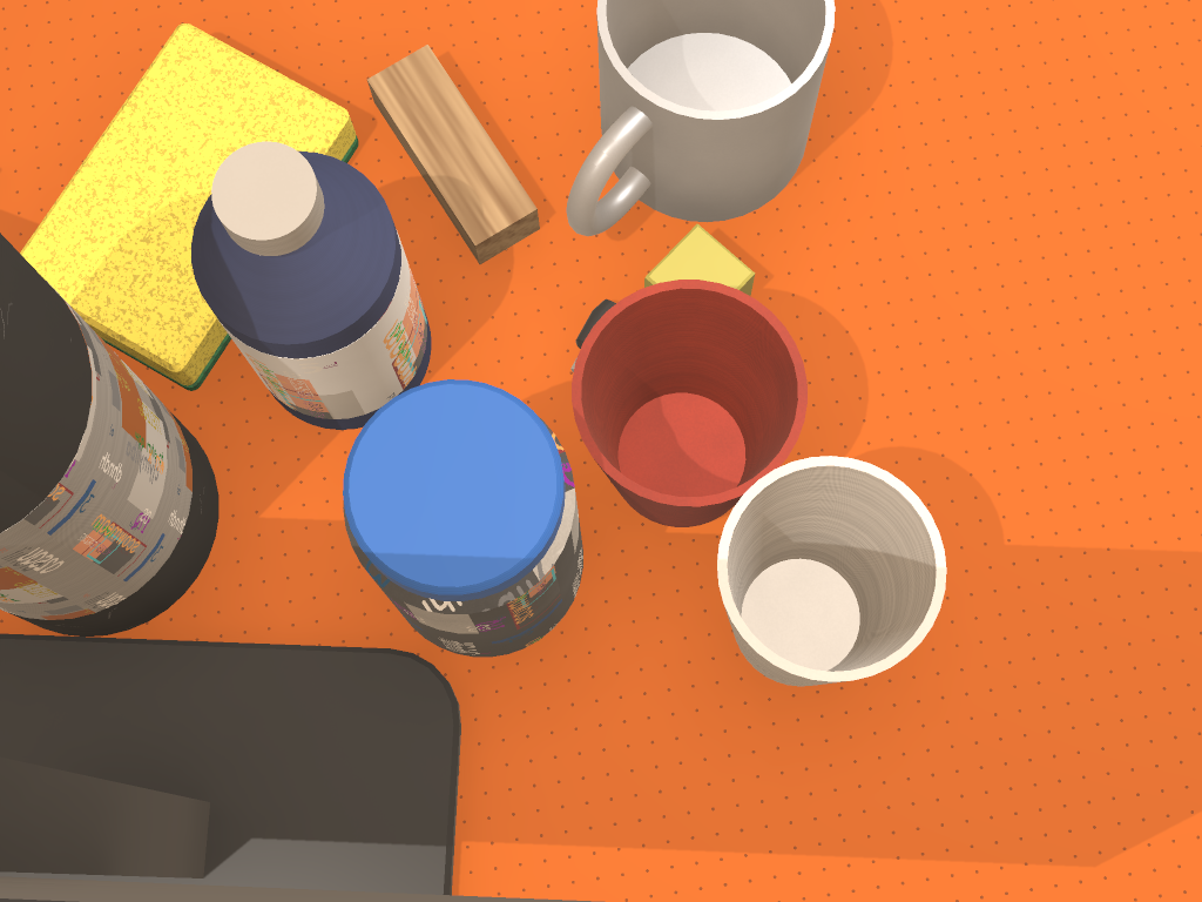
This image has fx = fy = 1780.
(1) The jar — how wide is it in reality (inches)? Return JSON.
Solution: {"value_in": 2.7}
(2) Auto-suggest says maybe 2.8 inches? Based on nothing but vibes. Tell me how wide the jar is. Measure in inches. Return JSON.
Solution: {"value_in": 2.7}
